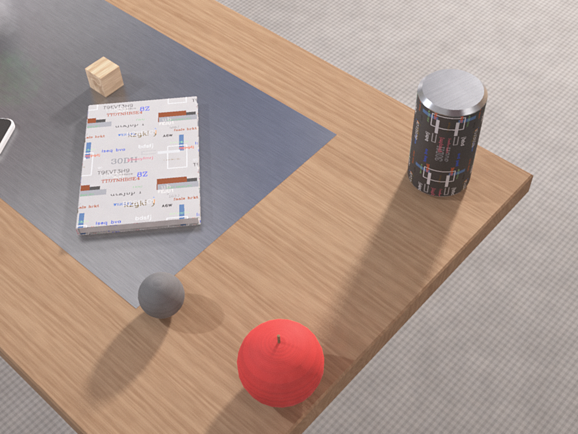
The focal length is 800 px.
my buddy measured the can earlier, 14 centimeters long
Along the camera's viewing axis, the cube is 98.6 centimeters out.
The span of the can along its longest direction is 14 centimeters.
